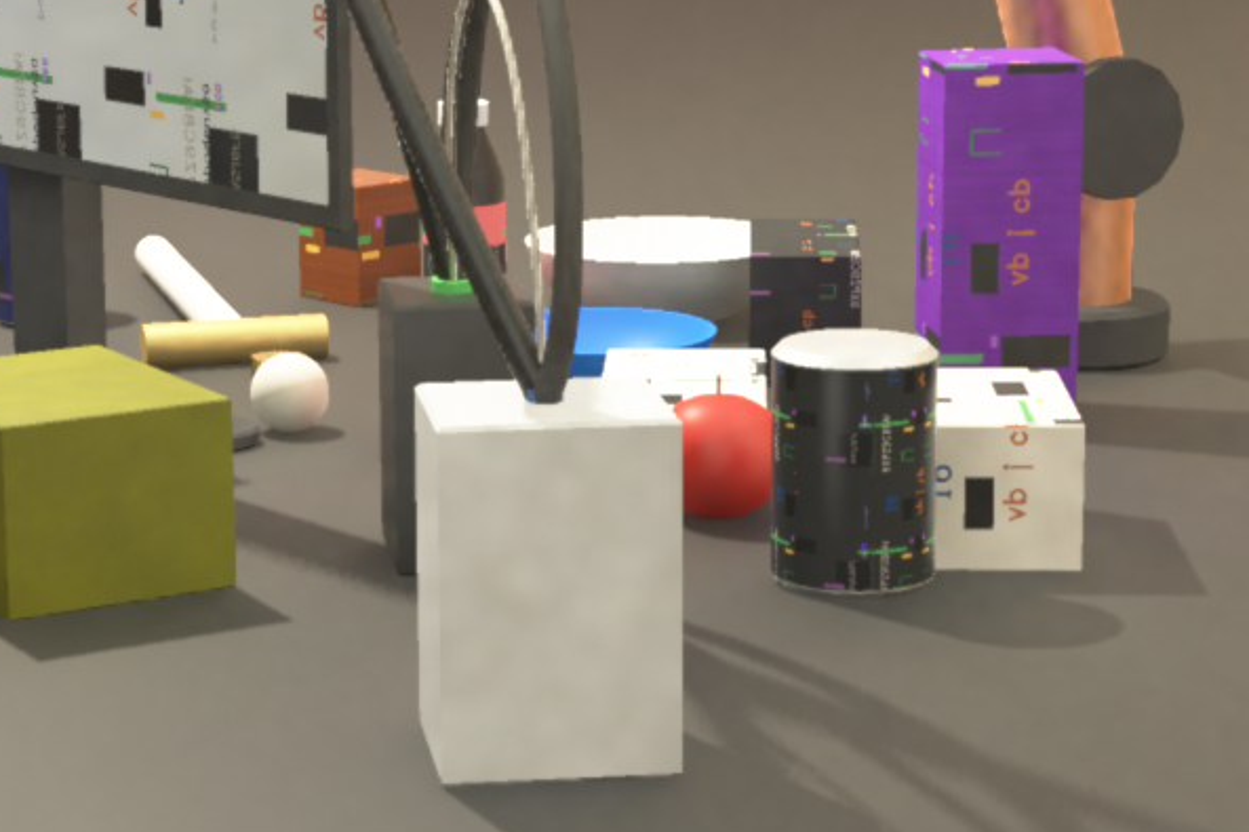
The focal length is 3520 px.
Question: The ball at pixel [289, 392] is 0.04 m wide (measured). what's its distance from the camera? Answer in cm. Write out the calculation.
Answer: Real size = 4.0 cm (as stated)
Edges: (251, 392), (327, 392)
Size in the image = 327 - 251 = 76 px
Distance from the camera = focal length · real size / size in the image = 3520 · 4.0 / 76 = 185.3 cm
